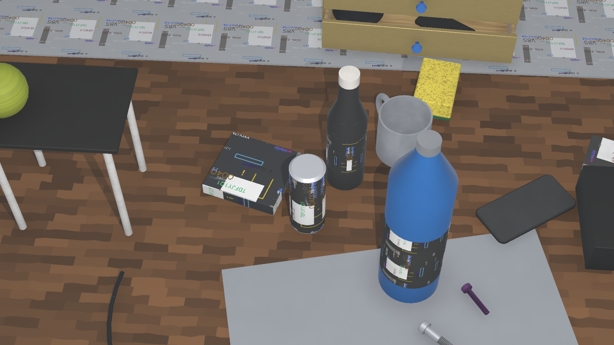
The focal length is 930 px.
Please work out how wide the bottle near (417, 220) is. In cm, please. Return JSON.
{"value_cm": 8.4}
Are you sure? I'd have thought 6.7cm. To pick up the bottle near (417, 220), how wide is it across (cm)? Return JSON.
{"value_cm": 8.4}
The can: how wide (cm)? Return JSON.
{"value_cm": 5.2}
